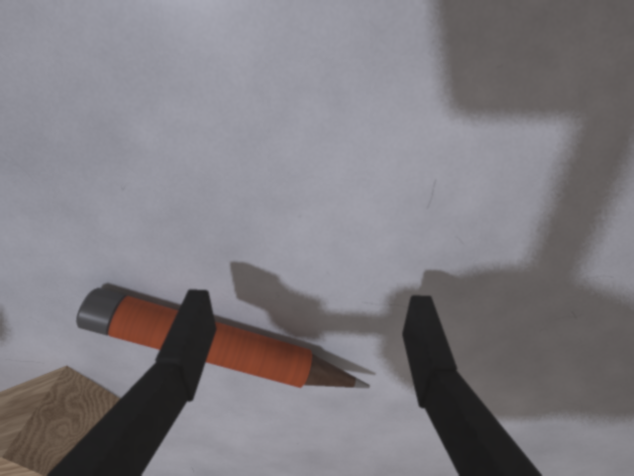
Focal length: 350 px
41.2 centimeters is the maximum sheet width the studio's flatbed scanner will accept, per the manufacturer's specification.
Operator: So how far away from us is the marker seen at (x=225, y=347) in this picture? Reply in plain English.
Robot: Along the camera's viewing axis, the marker seen at (x=225, y=347) is 14.1 centimeters out.
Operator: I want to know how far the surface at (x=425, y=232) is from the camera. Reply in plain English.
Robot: Relative to the camera, the surface at (x=425, y=232) sits at a depth of 11.9 centimeters.
